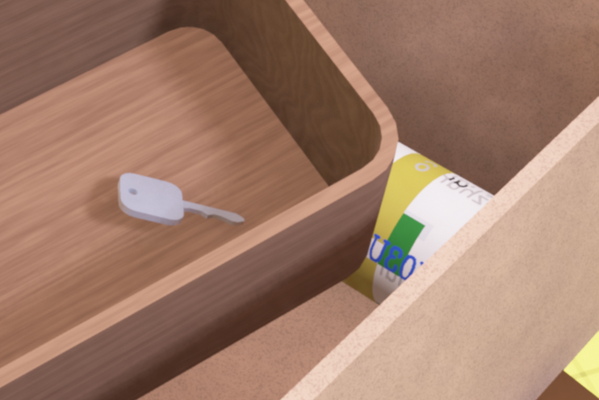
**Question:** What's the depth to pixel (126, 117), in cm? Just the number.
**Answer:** 59

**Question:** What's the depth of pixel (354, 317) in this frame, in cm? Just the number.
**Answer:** 66.2

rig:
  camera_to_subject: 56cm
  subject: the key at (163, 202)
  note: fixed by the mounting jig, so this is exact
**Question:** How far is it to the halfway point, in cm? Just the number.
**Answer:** 28

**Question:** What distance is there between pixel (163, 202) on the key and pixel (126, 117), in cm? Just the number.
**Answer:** 5.1

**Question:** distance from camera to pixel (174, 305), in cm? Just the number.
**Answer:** 48.4

